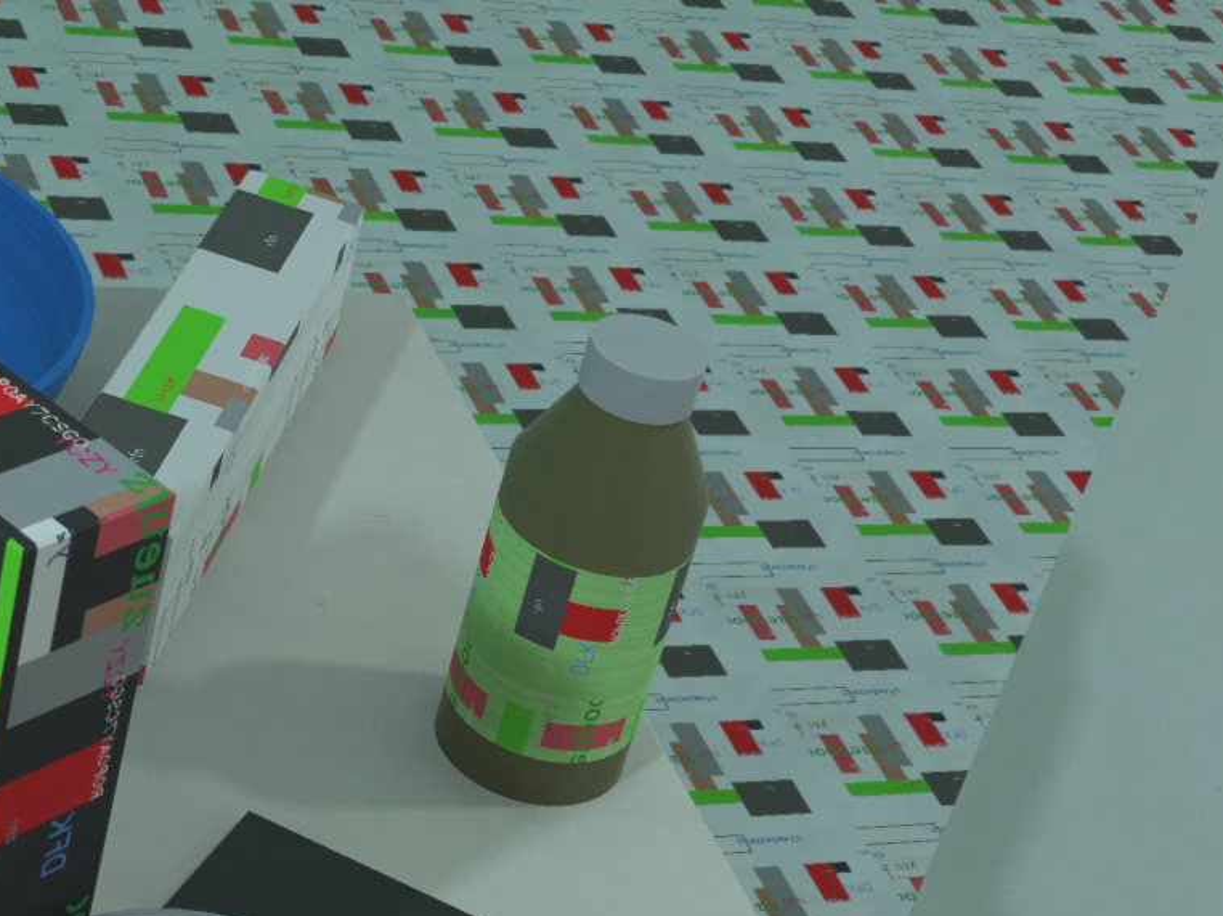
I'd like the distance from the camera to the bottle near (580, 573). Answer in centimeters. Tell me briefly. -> Around 78.2 centimeters.
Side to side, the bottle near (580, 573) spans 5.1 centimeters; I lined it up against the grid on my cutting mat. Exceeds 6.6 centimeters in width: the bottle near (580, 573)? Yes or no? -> No
